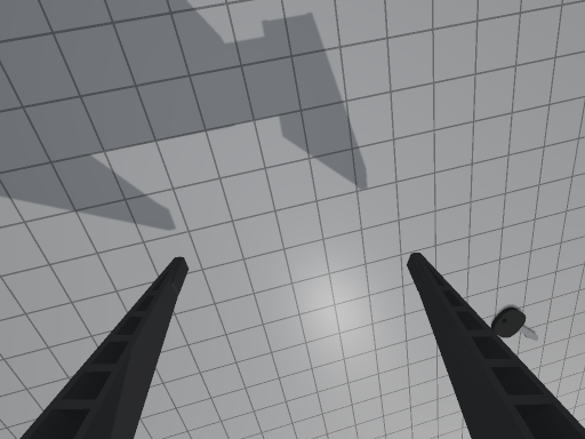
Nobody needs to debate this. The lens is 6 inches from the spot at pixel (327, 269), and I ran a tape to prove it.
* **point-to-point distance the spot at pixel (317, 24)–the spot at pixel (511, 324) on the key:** 9 inches
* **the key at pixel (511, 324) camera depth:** 7 inches
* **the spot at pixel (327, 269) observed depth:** 6 inches
